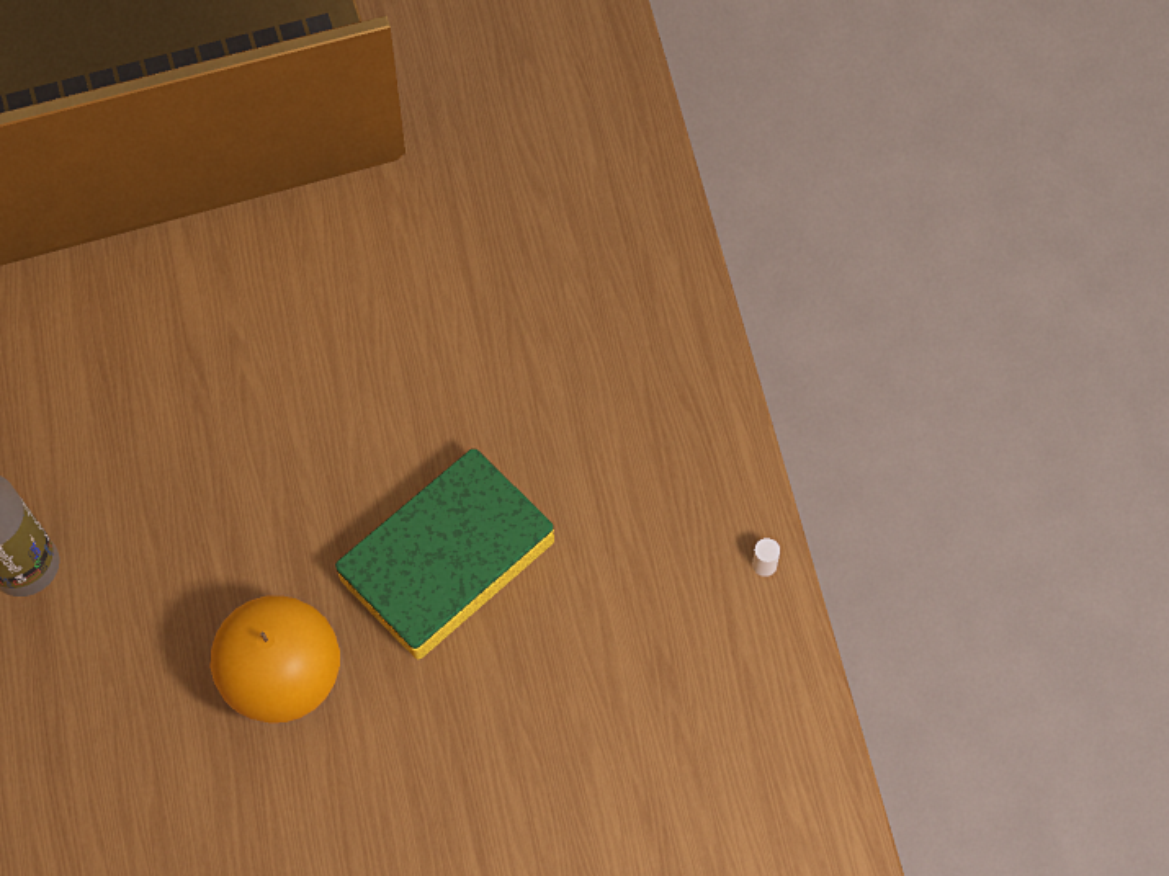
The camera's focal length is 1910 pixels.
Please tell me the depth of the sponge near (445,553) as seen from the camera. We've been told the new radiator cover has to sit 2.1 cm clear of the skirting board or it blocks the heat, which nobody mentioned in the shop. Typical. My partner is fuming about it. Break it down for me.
Real size ≈ 11.7 cm
Edges: (373, 615), (517, 489)
Apparent size = √((517 − 373)² + (615 − 489)²) = 191 px
Distance = focal length × real size ÷ apparent size = 1910 × 11.7 ÷ 191 = 117.0 cm
